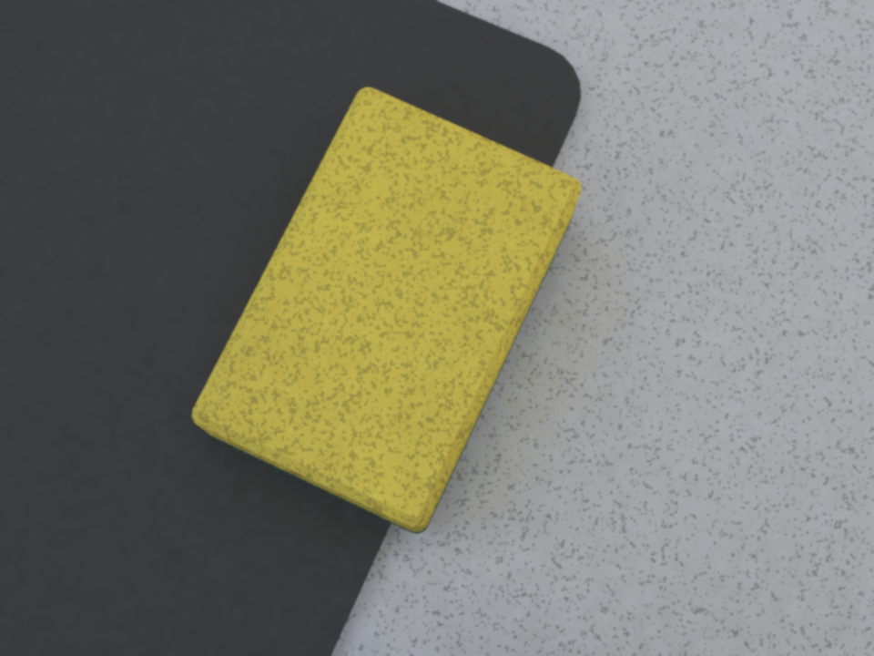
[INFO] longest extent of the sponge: 0.09 m
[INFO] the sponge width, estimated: 0.06 m
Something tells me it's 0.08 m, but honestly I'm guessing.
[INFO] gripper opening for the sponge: 0.06 m
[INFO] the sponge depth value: 0.28 m
